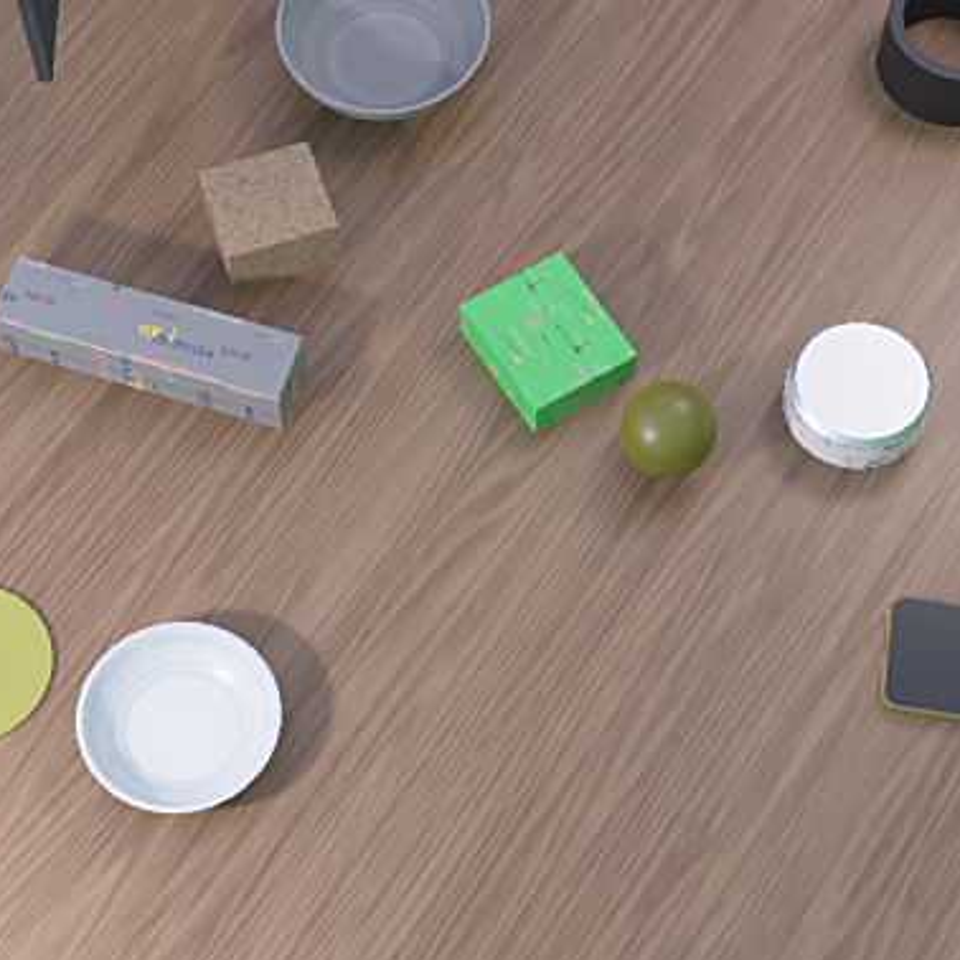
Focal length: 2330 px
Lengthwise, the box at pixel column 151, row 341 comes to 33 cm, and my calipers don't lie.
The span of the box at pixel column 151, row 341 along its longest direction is 33 cm.
